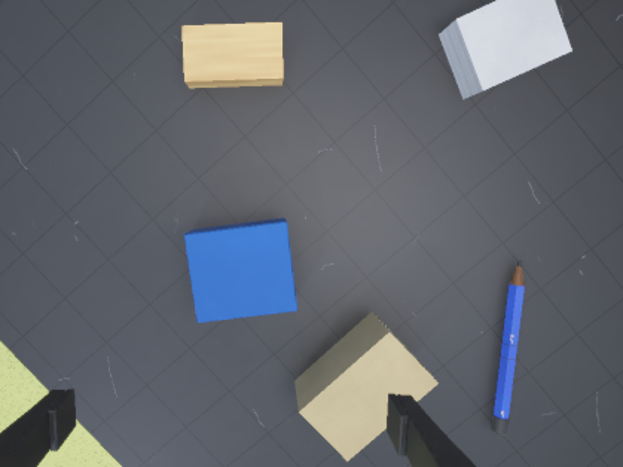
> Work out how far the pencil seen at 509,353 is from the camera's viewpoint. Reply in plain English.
Looks like 30.4cm.
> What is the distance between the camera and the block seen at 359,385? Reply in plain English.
About 26.1cm from the camera.
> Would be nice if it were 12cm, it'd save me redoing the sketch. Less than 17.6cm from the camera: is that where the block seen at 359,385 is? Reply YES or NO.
NO.
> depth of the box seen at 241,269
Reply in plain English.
Its depth is about 26cm.
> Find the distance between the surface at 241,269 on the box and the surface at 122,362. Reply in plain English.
Looks like 11.2cm.
